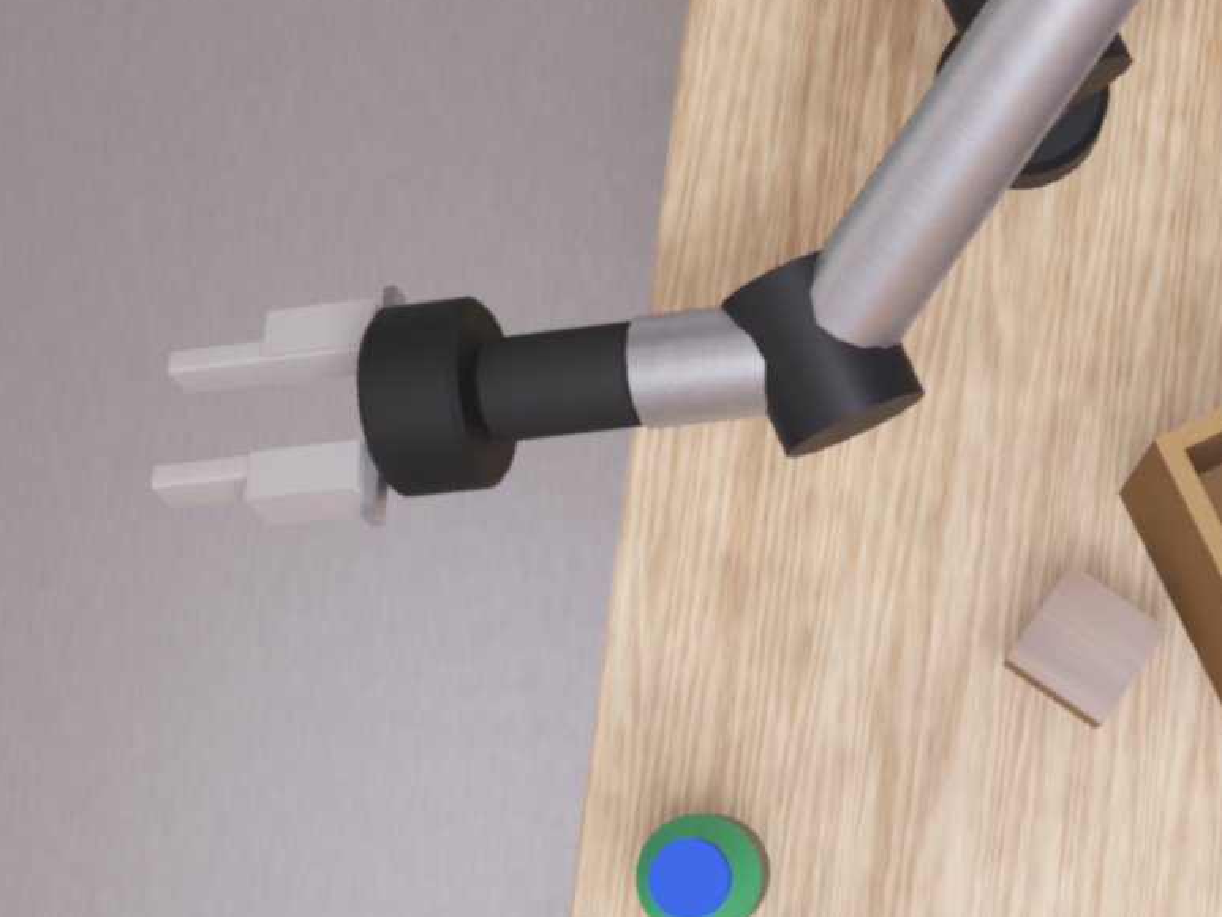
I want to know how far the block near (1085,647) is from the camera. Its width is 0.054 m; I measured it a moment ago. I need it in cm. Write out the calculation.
Actual size = 5.4 cm (your figure)
Edge pixels: (1038, 615), (1133, 680)
Size in pixels = √((1133 − 1038)² + (680 − 615)²) = 115 px
Focal length ≈ 2770 px
Distance from the camera = focal length × actual size / size in pixels = 2770 × 5.4 / 115 = 130.1 cm
